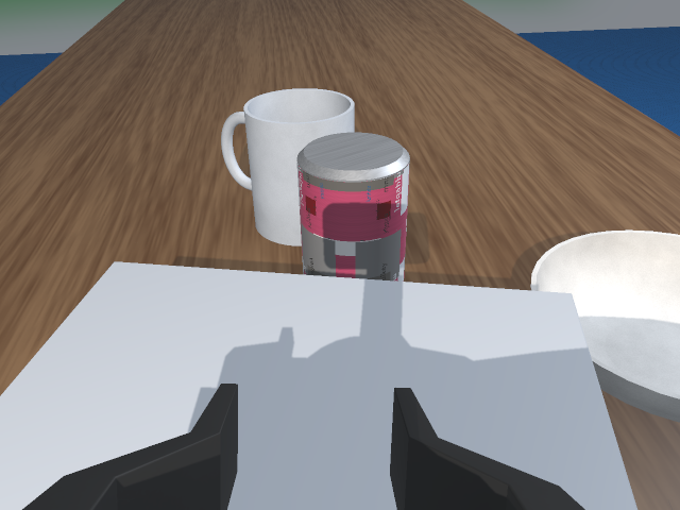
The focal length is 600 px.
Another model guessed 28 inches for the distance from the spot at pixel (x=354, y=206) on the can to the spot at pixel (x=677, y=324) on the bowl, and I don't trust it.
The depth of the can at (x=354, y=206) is 13.2 inches.
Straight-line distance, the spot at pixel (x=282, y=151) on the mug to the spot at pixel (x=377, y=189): 5.7 inches.
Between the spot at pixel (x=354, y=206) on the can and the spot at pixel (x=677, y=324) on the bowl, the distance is 9.2 inches.
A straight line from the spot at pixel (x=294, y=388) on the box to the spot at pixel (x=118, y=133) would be 22.9 inches long.
